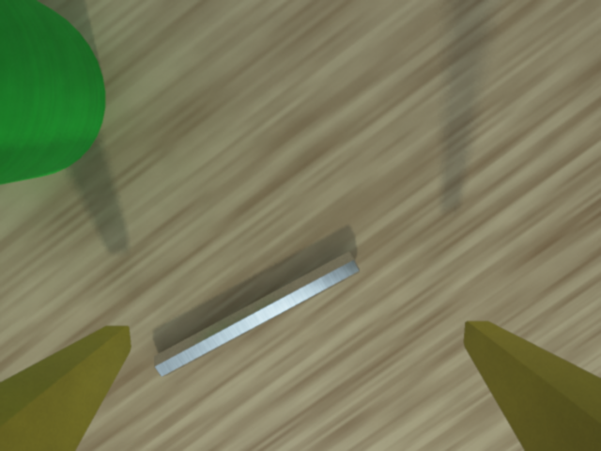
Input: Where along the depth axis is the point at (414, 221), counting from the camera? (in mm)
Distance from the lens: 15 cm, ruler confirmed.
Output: 150mm from the camera.
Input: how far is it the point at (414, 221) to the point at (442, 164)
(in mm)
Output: I get 21mm.
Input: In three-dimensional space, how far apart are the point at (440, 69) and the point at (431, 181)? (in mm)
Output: Straight line: 37mm.
